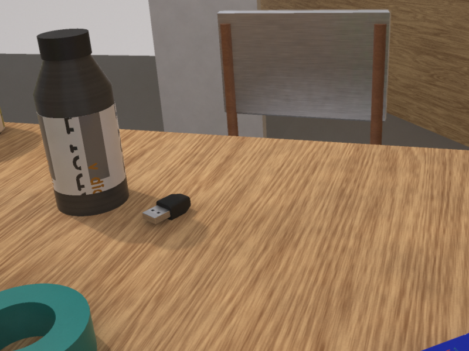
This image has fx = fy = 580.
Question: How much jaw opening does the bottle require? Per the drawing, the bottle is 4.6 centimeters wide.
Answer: 4.6 centimeters

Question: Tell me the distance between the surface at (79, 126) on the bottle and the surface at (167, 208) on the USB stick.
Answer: 7.2 centimeters

